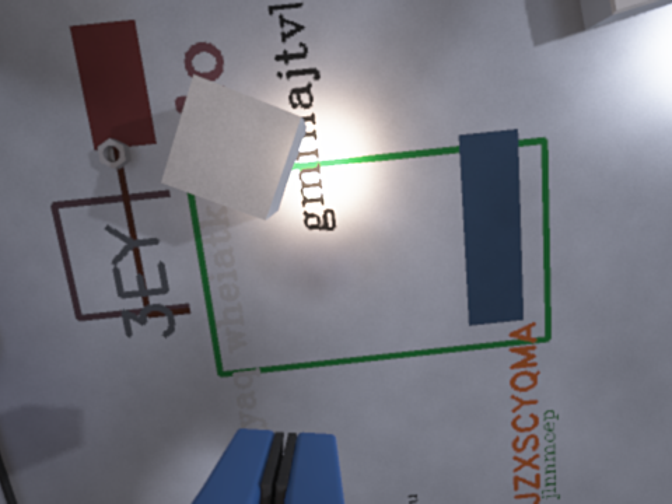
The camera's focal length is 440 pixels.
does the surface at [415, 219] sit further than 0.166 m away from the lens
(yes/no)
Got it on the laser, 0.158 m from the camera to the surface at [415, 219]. no
